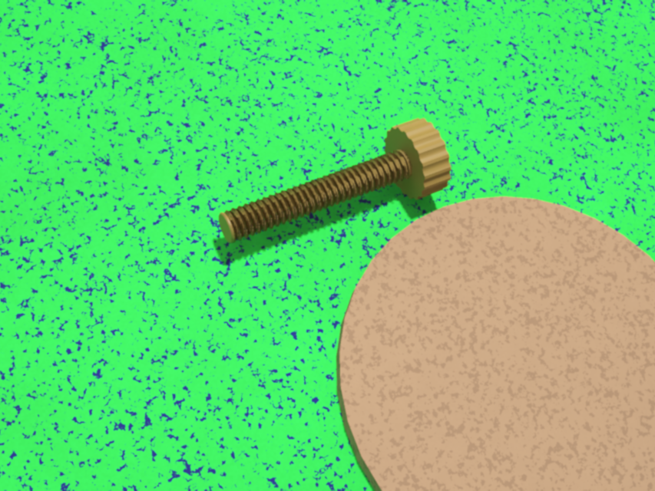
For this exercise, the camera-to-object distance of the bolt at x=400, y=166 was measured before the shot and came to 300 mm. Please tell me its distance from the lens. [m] 0.3
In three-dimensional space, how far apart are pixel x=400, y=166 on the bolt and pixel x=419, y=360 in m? 0.052
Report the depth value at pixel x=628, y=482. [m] 0.286
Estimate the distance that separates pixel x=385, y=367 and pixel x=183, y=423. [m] 0.052
